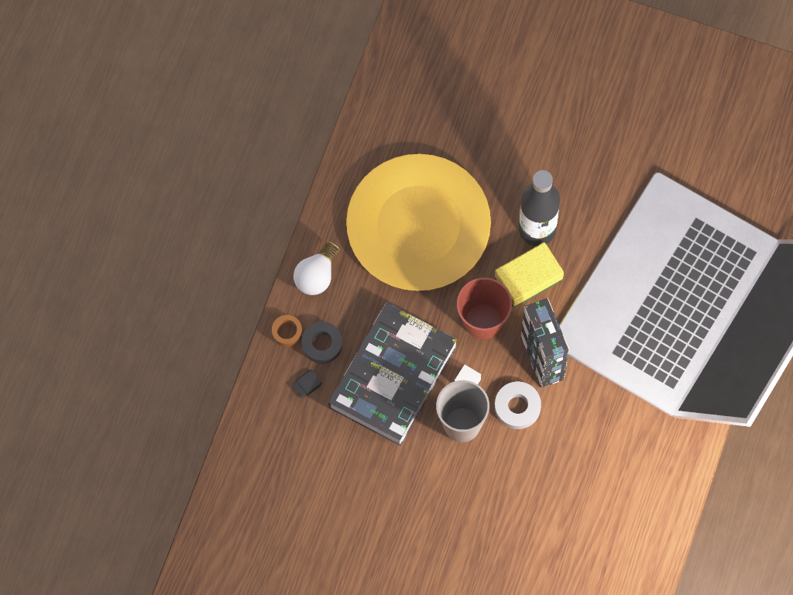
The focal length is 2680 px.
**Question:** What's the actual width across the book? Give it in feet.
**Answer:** 0.4 feet

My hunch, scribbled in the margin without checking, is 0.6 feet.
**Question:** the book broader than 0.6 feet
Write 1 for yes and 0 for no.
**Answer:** 0

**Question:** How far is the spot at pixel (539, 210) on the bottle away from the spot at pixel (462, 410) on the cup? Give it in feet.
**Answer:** 1.1 feet

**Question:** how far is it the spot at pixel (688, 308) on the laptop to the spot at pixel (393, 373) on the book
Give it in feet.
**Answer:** 1.6 feet

